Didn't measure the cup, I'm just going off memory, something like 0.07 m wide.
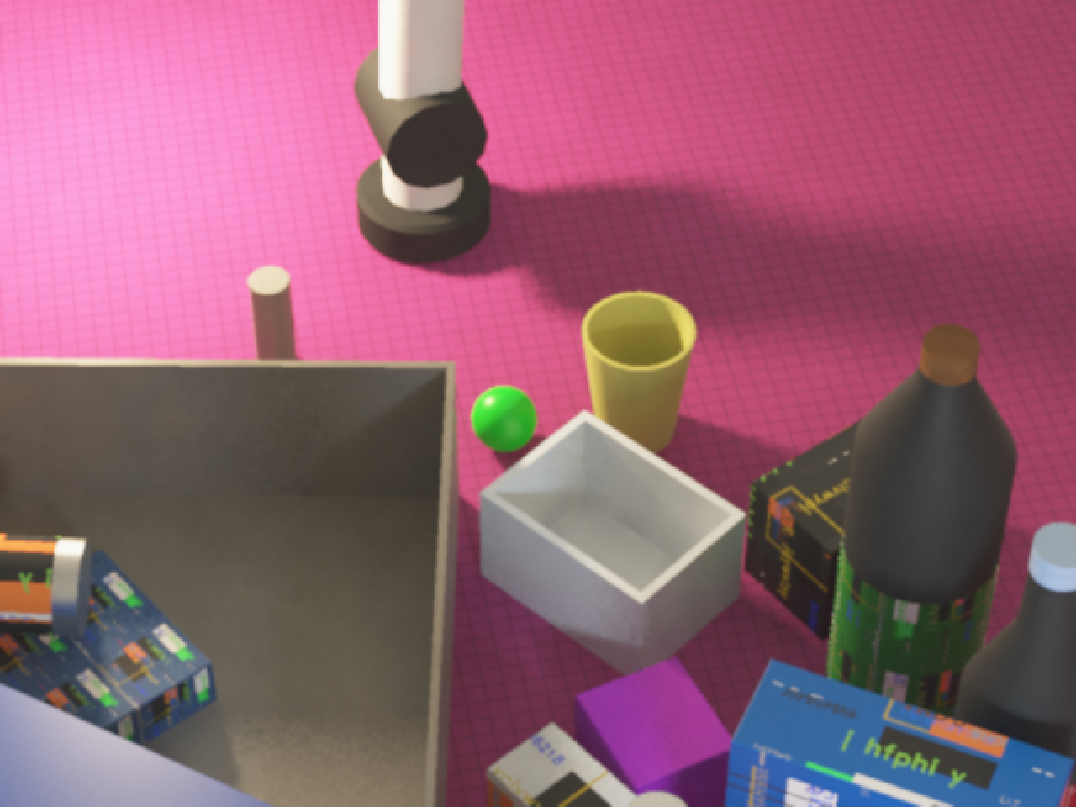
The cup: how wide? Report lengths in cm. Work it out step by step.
Distance from the camera ~ 172.0 cm
Edge pixels: (587, 358), (685, 381)
Span in pixels = sqrt((685 - 587)**2 + (381 - 358)**2) = 101 px
Focal length ~ 2690 px
True span = distance from the camera * span in pixels / focal length = 172.0 * 101 / 2690 = 6.5 cm
